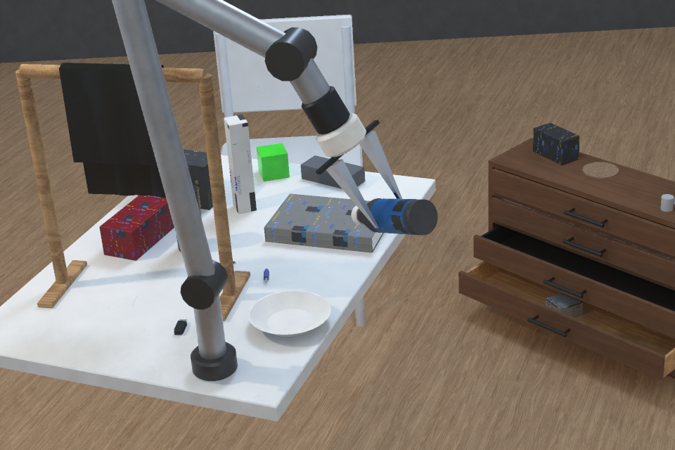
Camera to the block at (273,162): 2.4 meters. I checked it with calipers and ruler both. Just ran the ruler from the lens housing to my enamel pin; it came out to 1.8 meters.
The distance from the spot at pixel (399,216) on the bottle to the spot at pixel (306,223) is 0.62 meters.
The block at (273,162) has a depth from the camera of 2.4 meters.
